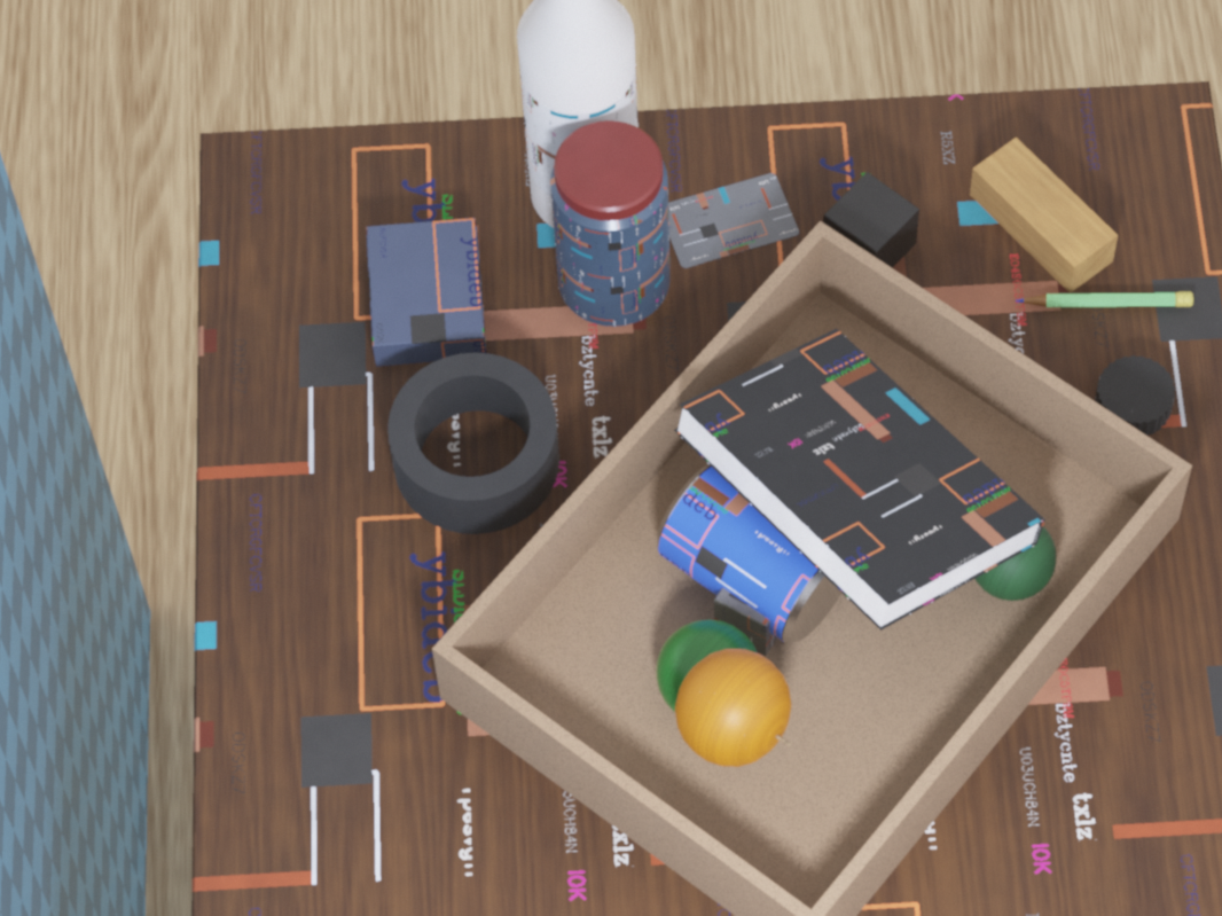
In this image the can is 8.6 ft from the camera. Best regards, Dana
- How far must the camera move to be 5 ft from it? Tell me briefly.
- That comes to 3.6 ft.
